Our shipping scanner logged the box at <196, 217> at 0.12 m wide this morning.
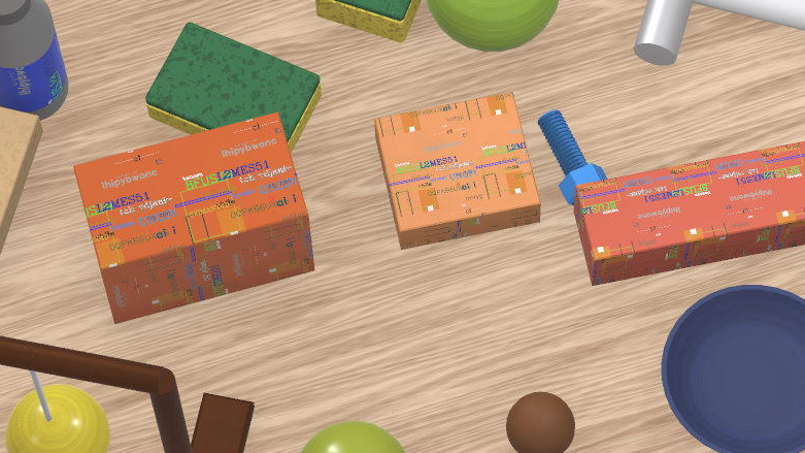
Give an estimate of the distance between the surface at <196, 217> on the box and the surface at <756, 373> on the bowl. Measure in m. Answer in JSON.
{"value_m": 0.33}
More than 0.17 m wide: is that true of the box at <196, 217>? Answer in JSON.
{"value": false}
